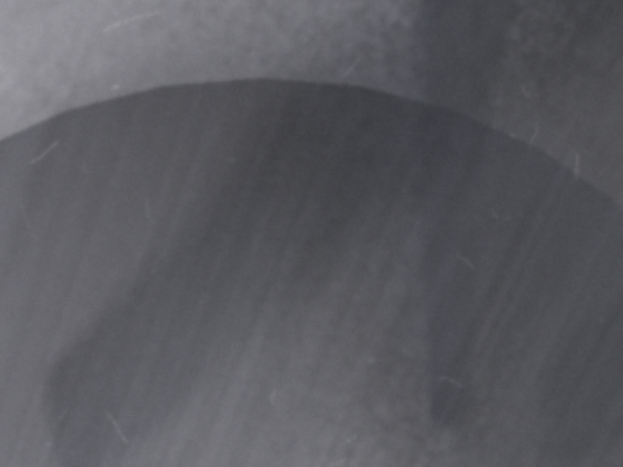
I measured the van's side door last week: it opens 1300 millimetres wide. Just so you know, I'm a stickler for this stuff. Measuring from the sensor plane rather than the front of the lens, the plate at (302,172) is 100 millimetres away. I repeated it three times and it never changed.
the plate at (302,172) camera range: 100 millimetres.
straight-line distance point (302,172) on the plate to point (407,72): 11 millimetres.
